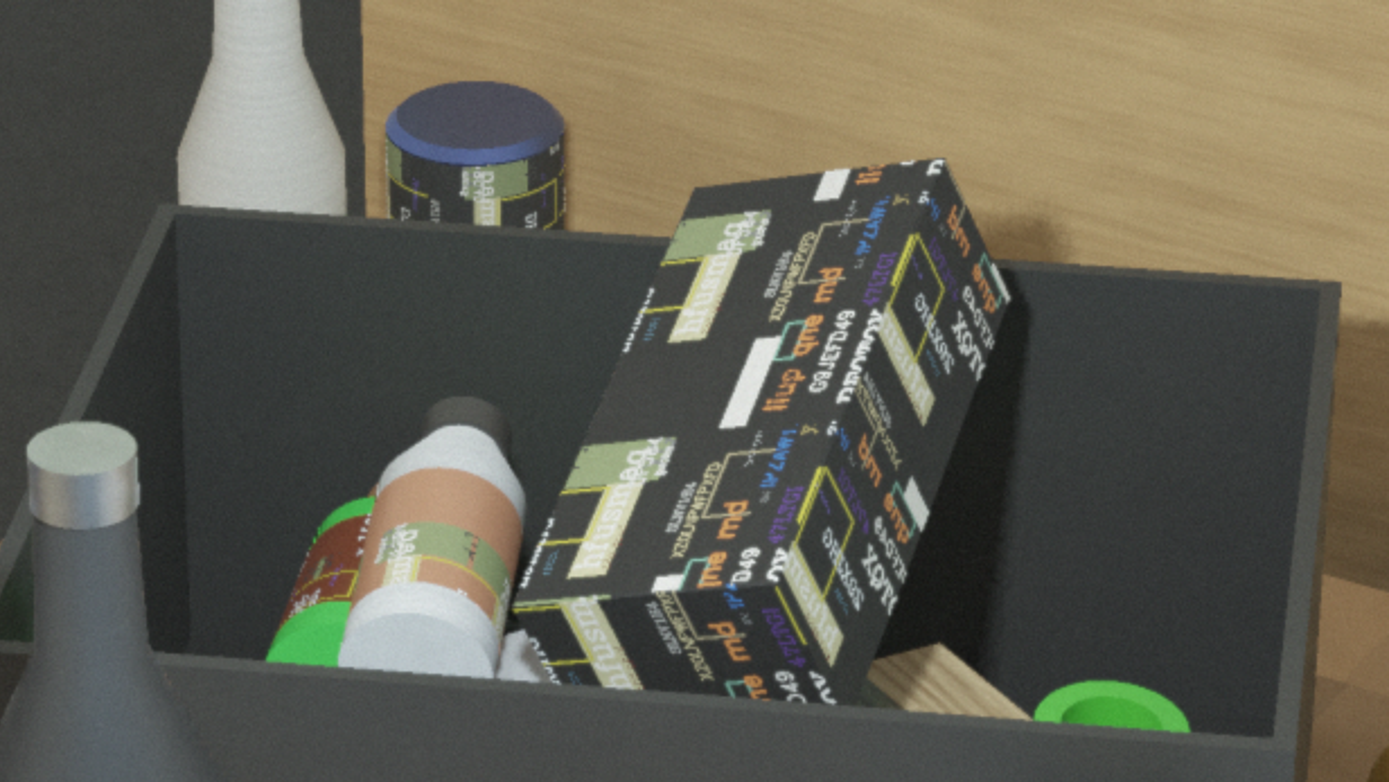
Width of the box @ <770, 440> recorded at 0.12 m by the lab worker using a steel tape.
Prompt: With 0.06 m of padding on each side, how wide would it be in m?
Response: Going by the figure you gave, it's 0.24 m.

